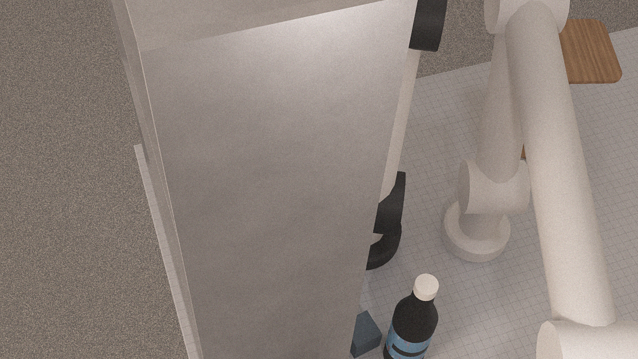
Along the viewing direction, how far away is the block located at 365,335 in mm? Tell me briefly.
It's 1150 mm away.
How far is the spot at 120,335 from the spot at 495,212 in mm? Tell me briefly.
About 1336 mm apart.
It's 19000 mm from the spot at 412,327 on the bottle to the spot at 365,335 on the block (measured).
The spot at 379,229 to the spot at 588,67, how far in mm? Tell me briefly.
Around 407 mm, point to point.
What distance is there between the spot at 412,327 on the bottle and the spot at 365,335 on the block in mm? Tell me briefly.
I think there's been a mix-up: it looks like 125 mm, not 19000 mm.
